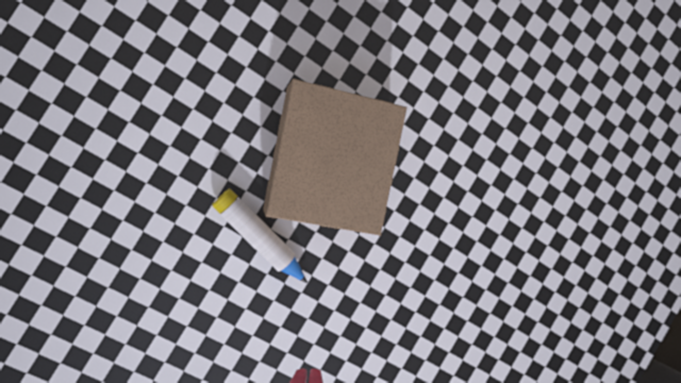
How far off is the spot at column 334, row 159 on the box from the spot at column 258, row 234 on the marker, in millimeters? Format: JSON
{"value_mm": 80}

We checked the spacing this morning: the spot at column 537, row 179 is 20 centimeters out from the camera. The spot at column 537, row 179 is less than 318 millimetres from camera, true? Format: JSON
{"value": true}

